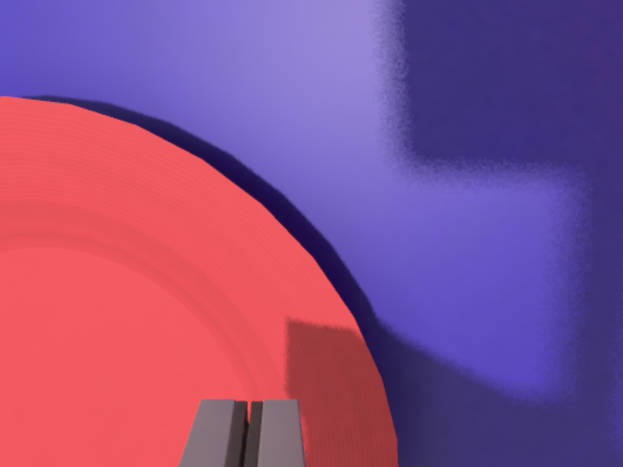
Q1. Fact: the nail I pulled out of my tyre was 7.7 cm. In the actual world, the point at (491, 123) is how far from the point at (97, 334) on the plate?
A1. The Euclidean distance from the point at (97, 334) on the plate to the point at (491, 123) measures 12.7 cm.

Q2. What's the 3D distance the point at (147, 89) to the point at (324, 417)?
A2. A string stretched from the point at (147, 89) to the point at (324, 417) would measure 10 cm.

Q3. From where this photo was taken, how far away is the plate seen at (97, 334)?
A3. The camera depth at the plate seen at (97, 334) is 17.8 cm.

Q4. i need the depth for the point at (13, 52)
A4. Measured from the camera, the point at (13, 52) is 16 cm away.

